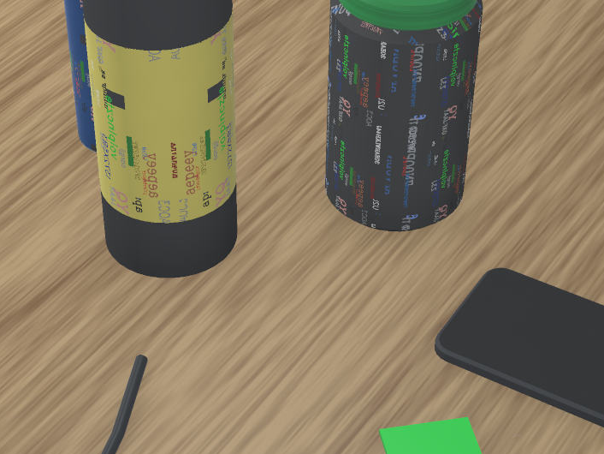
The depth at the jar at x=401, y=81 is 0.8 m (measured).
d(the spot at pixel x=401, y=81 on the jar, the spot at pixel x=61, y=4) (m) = 0.35
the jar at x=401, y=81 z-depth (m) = 0.8
